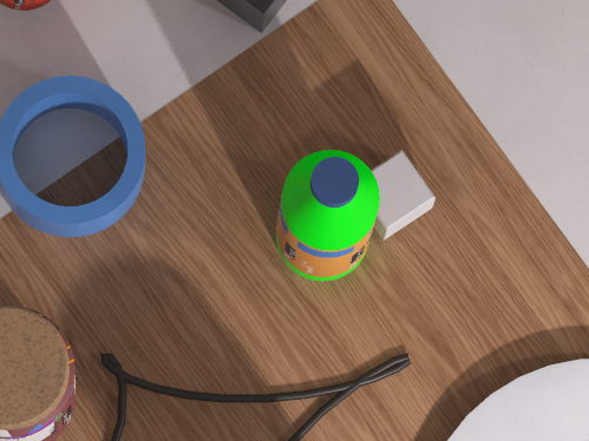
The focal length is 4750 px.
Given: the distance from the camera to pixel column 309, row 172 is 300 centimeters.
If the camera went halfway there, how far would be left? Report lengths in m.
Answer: It works out to 1.5 m.
